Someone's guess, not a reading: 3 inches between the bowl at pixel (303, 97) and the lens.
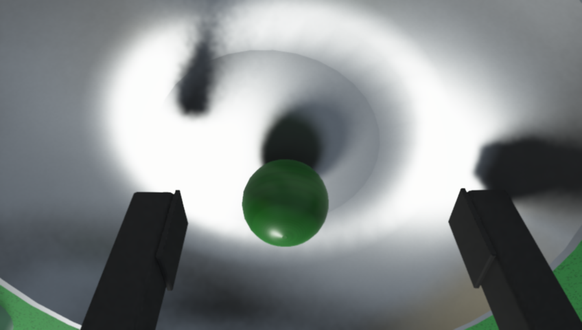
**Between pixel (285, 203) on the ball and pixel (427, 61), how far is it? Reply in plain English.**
Straight line: 2 inches.

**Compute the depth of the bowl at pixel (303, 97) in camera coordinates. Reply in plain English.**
Depth: 5 inches.

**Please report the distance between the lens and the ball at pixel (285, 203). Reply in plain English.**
5 inches, roughly.

